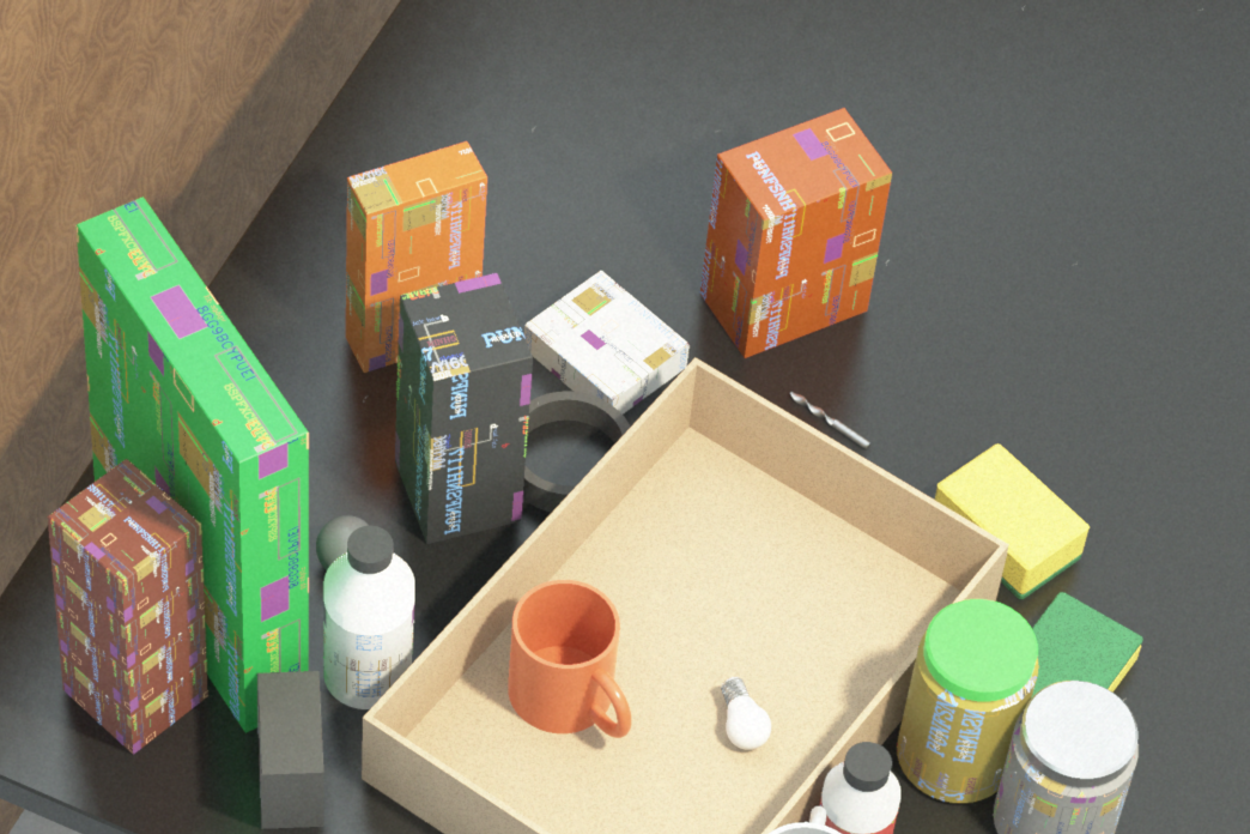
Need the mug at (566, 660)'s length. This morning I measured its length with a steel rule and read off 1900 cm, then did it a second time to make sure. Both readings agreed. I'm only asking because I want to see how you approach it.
Roughly 10 cm. The 1900 cm figure must have the wrong number or unit.
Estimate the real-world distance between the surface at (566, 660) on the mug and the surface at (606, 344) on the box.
26 cm
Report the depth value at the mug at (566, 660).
268 cm
